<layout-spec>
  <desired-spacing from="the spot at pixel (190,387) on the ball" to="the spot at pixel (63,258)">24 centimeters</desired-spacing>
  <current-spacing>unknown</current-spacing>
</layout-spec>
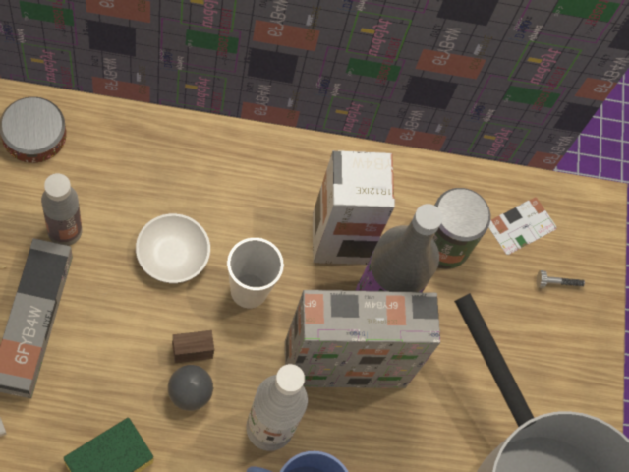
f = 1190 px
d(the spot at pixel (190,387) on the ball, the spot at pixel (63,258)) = 23 centimeters
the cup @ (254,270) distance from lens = 155 centimeters
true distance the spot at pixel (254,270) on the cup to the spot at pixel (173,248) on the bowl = 11 centimeters
